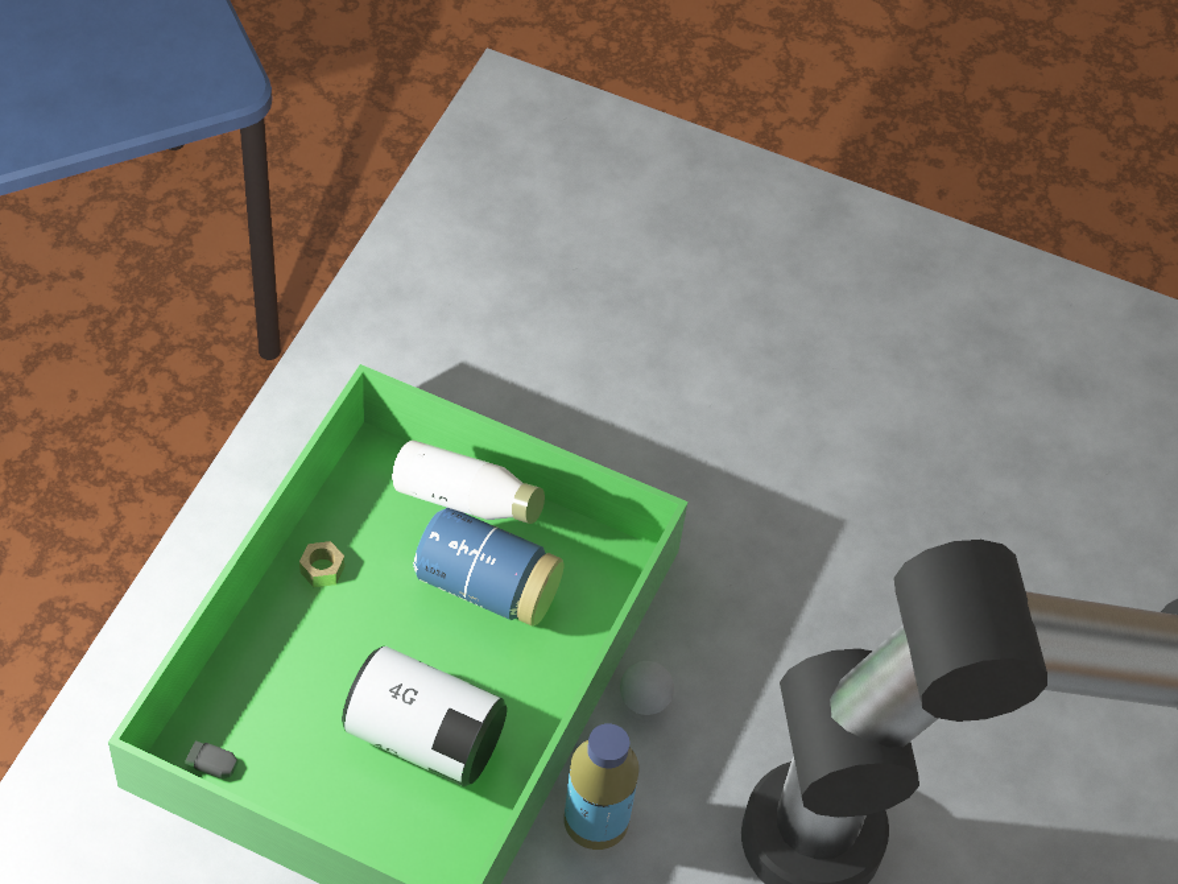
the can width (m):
0.07
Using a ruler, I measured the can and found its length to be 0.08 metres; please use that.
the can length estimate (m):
0.08
